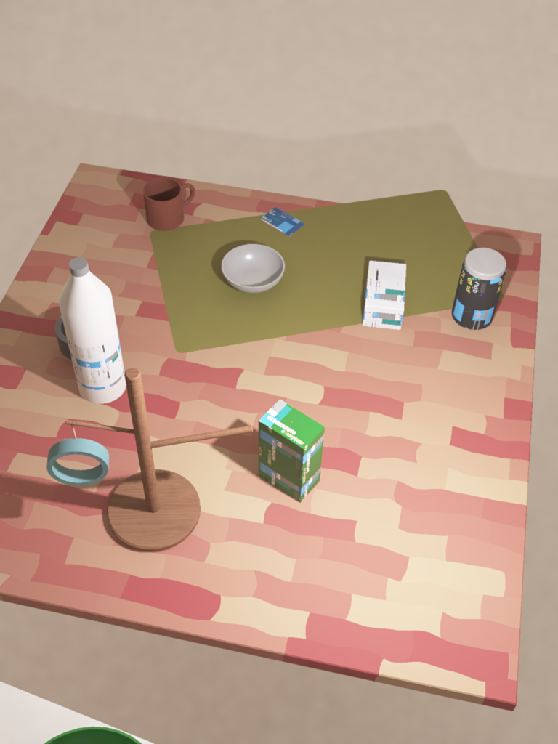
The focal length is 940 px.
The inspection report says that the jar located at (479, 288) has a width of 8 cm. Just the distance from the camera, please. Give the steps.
Physical size: about 8.0 cm (from the question)
Opposite edges: (458, 283), (499, 293)
Apparent size = sqrt((499 - 458)^2 + (293 - 283)^2) = 42 px
Distance from the camera = focal length * physical size / apparent size = 940 * 8.0 / 42 = 179.0 cm
